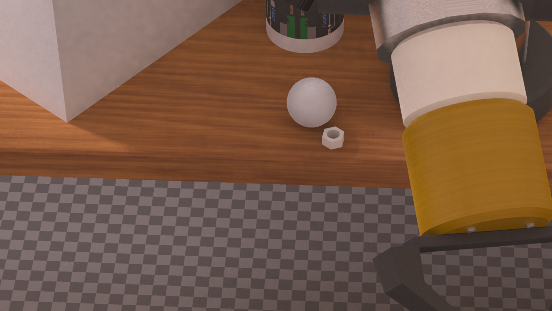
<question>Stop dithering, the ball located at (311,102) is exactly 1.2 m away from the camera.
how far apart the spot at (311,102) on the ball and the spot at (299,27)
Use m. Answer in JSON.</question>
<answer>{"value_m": 0.09}</answer>
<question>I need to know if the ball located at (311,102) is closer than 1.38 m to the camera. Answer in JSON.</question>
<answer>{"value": true}</answer>
